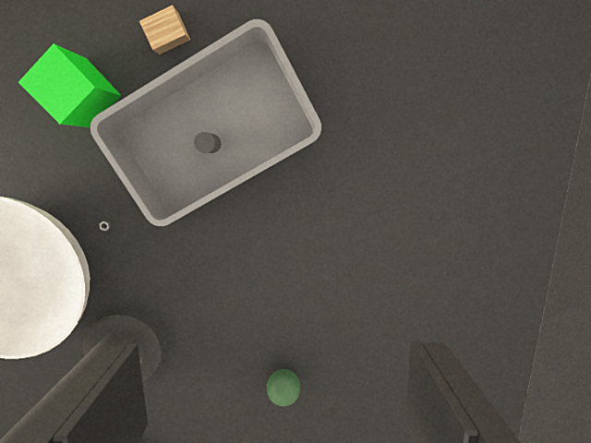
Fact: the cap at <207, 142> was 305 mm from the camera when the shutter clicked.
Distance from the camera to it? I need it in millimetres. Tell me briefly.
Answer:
305 mm, going by the figure you gave.
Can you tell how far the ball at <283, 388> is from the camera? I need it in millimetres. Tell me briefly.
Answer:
352 mm from the camera.
